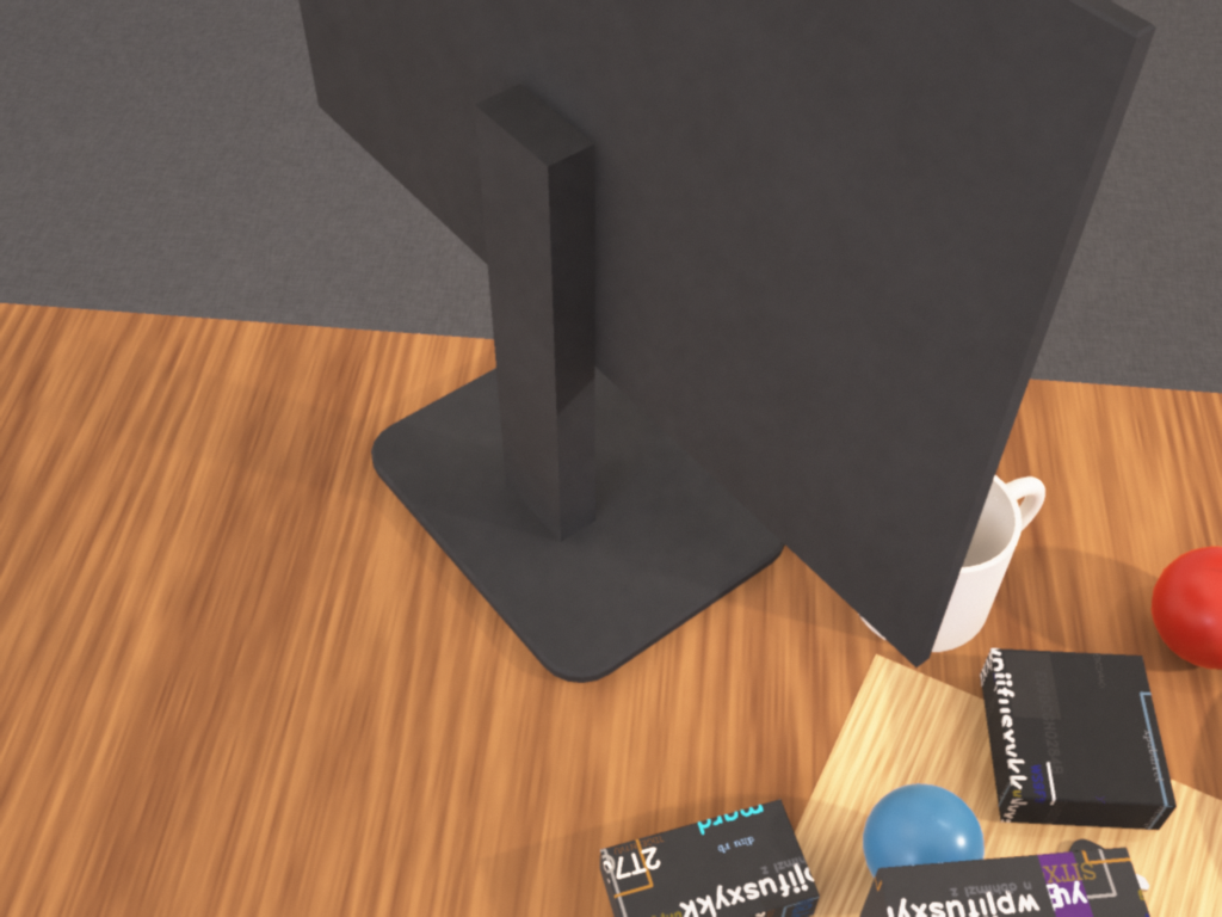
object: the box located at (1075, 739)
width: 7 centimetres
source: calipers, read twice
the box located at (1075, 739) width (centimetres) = 7
